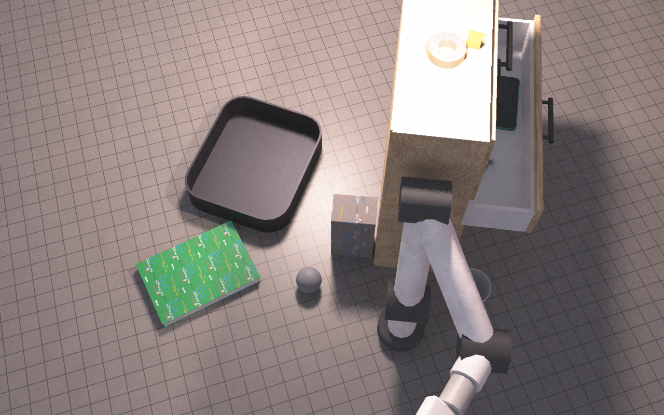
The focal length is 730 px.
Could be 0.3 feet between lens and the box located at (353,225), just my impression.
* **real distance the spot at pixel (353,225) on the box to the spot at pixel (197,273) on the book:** 1.2 feet
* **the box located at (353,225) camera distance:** 5 feet
